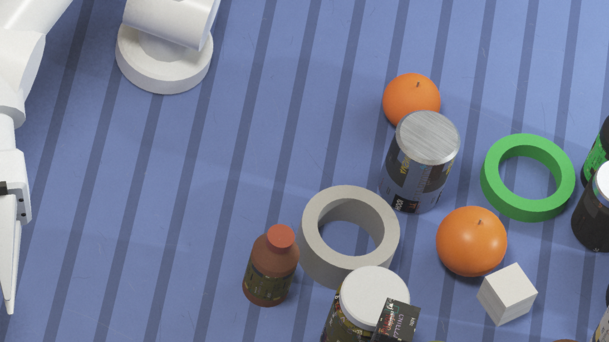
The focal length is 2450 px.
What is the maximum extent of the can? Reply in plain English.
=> Roughly 0.12 meters at its longest.
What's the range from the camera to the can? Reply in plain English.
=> 2.71 meters.
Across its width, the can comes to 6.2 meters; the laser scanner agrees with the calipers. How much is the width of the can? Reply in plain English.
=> 6.2 meters can't be right. It looks like about 0.07 meters.
